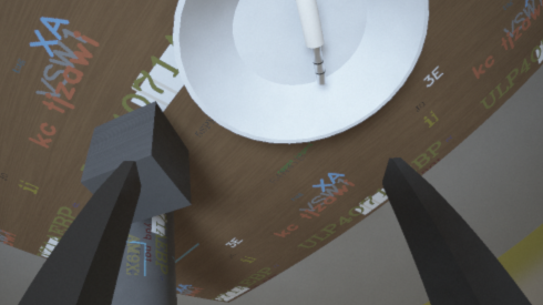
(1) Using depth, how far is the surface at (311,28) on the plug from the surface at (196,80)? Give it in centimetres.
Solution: 7 centimetres
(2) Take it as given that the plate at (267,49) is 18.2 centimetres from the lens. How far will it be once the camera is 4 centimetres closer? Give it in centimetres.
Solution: 14.2 centimetres
